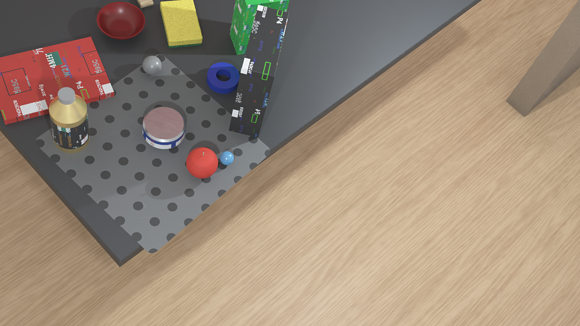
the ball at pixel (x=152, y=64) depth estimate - 5 ft
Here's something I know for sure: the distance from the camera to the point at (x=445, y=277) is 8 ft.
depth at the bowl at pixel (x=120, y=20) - 6 ft
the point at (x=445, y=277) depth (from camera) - 8 ft
